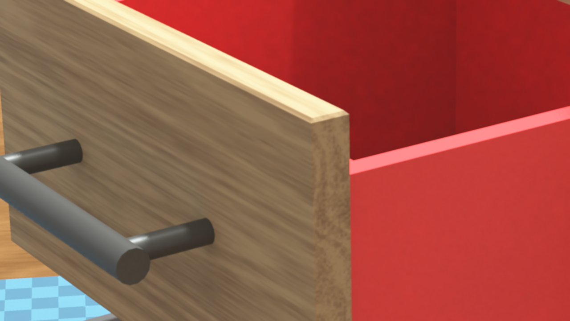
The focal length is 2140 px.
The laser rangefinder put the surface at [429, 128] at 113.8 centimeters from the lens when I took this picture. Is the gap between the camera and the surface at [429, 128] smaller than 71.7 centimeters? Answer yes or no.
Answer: No.
